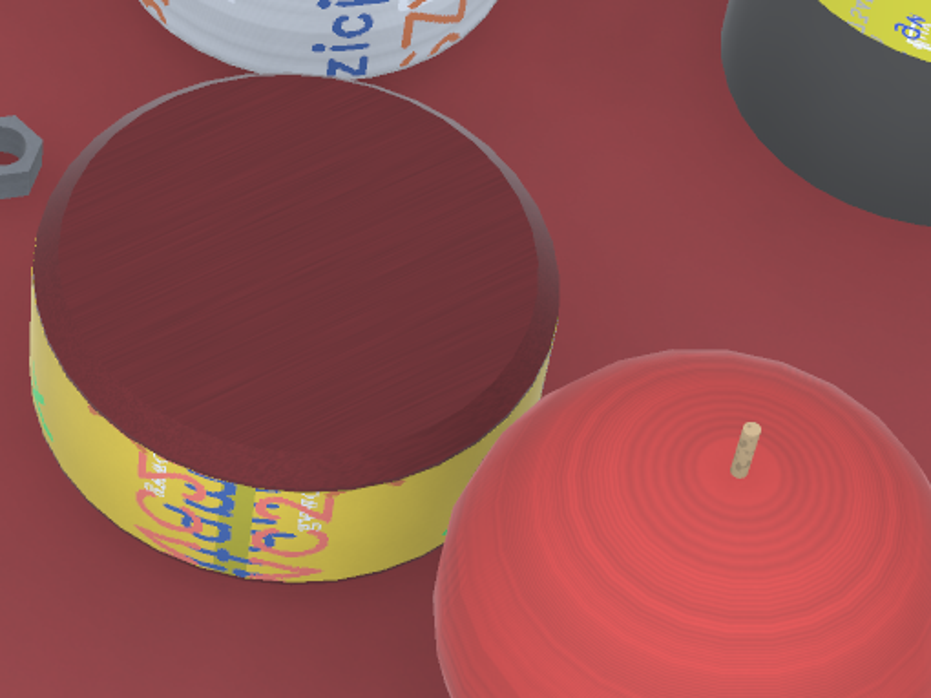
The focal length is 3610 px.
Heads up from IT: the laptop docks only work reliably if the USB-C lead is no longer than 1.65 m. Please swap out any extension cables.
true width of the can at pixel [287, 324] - 0.08 m
